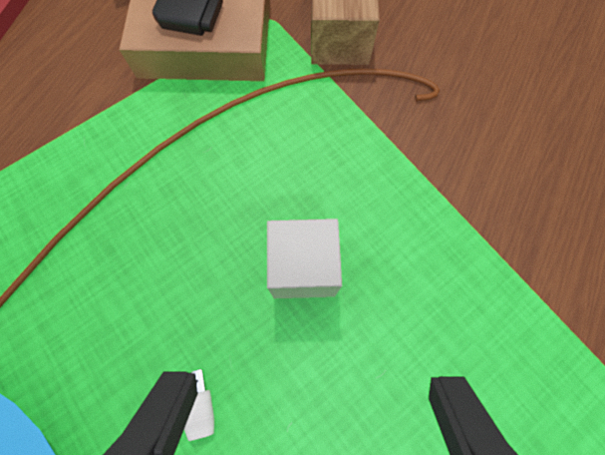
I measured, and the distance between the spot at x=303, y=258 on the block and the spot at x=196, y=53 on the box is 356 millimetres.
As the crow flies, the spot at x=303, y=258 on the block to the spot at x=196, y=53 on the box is 356 millimetres.
